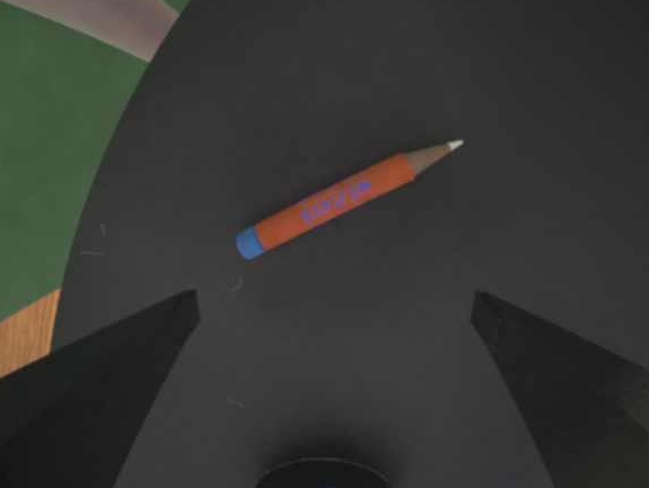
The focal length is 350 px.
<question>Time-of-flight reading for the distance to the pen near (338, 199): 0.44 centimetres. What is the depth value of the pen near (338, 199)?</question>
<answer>Roughly 12.5 centimetres. The 0.44 centimetres figure must have the wrong number or unit.</answer>
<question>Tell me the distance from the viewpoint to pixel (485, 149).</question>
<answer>roughly 12.9 centimetres</answer>
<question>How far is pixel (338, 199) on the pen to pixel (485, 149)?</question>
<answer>roughly 6.5 centimetres</answer>
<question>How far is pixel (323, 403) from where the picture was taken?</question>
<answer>roughly 15.9 centimetres</answer>
